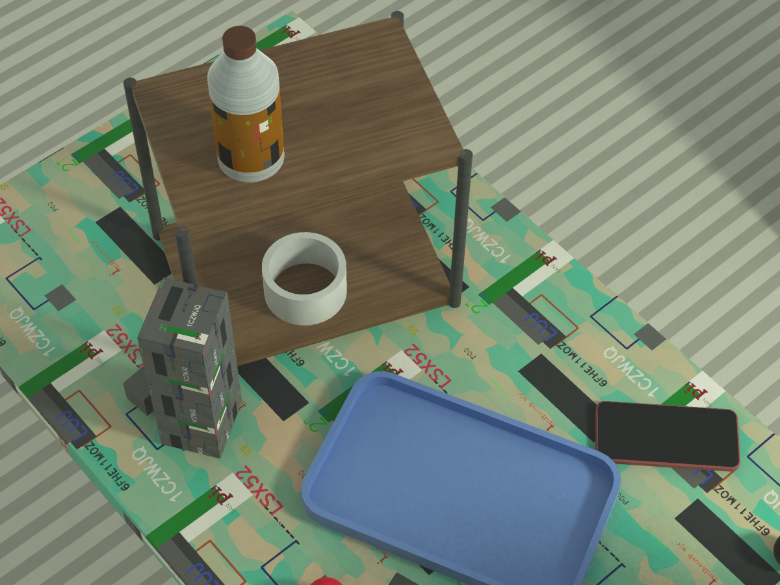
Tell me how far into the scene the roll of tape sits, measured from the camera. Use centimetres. 176 centimeters
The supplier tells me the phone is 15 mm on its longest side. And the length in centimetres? 15 mm can't be right. It looks like about 15 centimeters.
